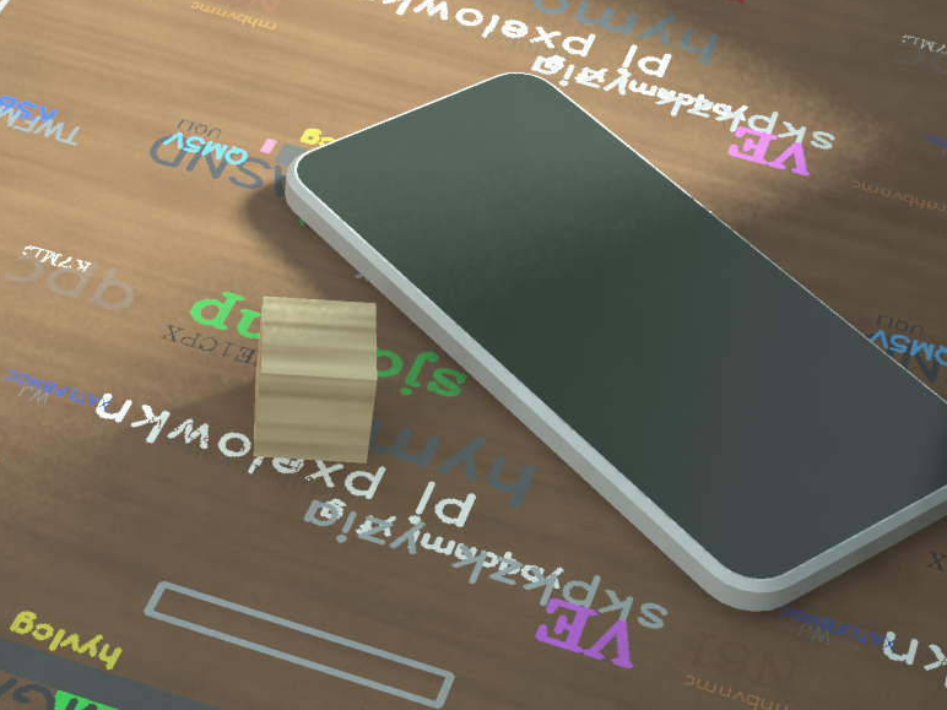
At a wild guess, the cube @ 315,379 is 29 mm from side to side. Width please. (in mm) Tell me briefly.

I'd estimate 22 mm.

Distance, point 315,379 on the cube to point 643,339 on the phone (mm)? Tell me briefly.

74 mm or so.

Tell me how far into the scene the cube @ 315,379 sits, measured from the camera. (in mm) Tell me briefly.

I'd say 543 mm.

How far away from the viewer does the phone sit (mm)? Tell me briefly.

I'd say 578 mm.

